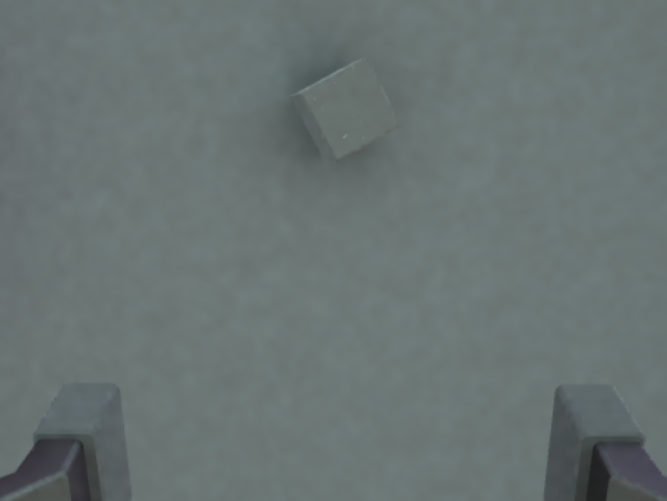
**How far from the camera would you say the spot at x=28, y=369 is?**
About 404 mm.

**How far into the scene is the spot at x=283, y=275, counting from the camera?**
About 421 mm.

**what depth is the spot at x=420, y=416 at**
About 447 mm.

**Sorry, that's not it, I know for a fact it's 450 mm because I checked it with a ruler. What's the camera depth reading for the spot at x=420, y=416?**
450 mm.

